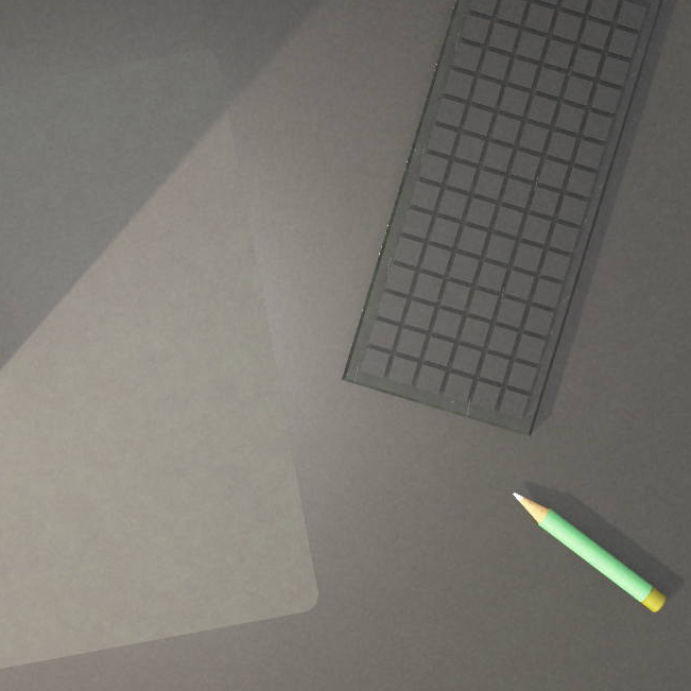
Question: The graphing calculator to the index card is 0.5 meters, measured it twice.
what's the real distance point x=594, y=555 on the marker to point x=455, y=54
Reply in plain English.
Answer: From point x=594, y=555 on the marker to point x=455, y=54 it is 0.34 meters.

